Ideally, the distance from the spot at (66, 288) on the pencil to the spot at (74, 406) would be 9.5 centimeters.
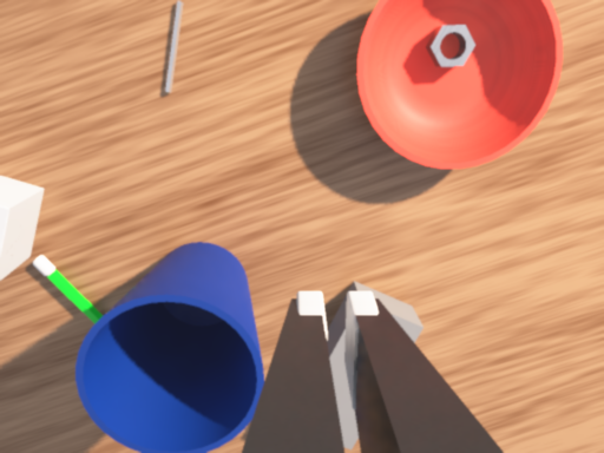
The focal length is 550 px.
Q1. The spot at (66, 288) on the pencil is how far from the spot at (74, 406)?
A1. roughly 8.2 centimeters

